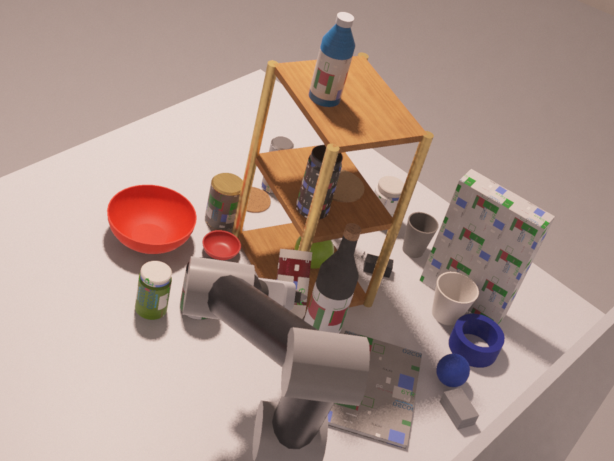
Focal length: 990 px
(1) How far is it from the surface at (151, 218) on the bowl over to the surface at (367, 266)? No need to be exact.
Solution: 0.5 metres
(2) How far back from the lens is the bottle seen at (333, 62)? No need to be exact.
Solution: 1.7 metres
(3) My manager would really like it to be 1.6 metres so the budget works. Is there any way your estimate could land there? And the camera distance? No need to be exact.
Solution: 1.7 metres
